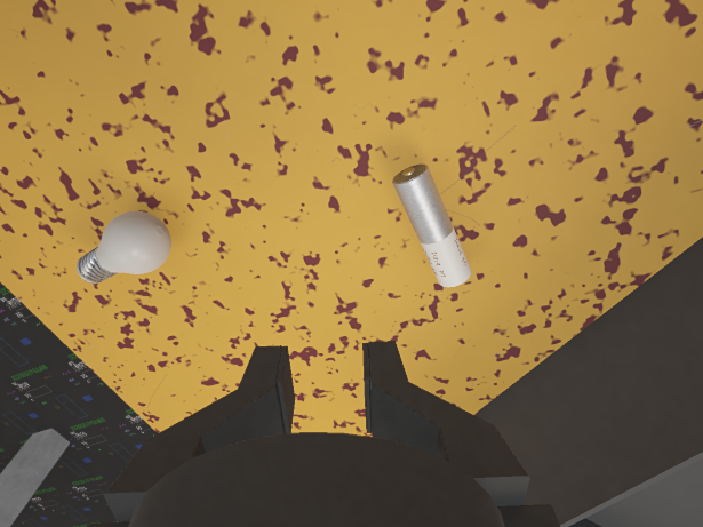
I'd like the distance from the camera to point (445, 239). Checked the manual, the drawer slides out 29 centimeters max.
17.4 centimeters

